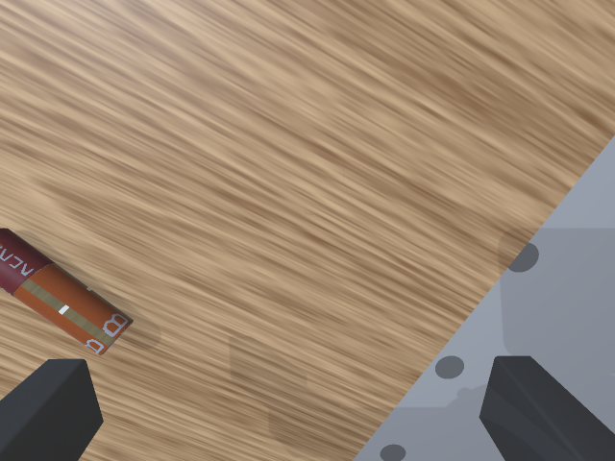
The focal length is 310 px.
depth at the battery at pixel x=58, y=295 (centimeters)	9.8
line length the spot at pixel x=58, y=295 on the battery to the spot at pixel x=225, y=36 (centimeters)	9.4
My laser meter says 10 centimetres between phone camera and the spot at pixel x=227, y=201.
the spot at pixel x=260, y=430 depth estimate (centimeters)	13
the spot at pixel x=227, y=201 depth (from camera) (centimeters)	10
